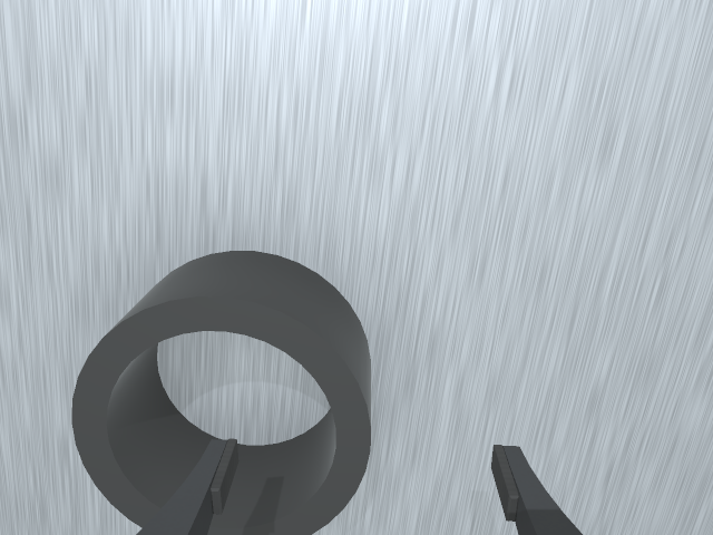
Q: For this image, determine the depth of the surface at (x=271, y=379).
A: 23.9 cm
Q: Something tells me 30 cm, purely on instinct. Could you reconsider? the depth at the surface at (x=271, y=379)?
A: 23.9 cm
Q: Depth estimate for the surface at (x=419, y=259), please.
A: 22.2 cm
